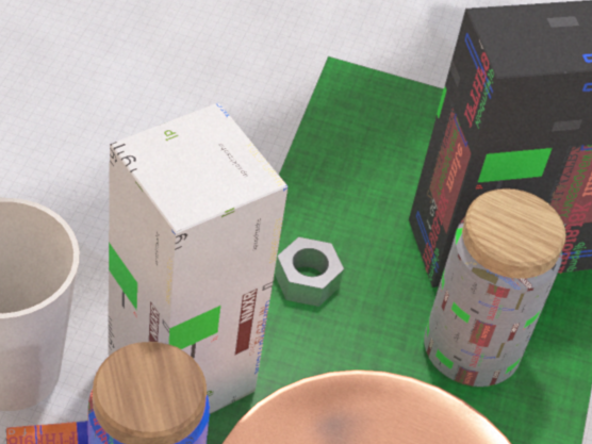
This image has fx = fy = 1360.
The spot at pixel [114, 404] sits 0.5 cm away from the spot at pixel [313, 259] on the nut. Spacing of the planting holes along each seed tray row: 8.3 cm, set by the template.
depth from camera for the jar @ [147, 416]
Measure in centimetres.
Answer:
68.1 cm
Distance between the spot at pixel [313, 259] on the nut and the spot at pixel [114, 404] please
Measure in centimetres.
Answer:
Roughly 26.2 cm. The 0.5 cm figure must have the wrong number or unit.
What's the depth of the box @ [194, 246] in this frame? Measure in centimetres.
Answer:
69.5 cm
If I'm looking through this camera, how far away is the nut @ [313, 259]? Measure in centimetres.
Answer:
91.6 cm
